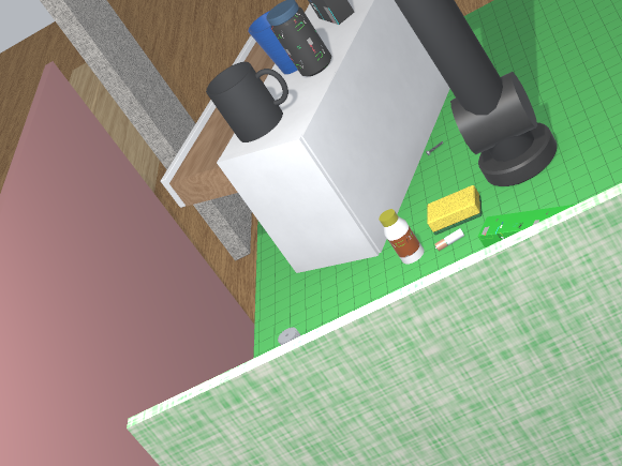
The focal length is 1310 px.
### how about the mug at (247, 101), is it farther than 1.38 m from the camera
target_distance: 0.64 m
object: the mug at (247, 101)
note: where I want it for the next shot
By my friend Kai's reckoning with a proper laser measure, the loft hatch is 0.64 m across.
Yes

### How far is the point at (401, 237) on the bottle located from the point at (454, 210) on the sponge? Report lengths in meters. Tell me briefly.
Roughly 0.1 m.

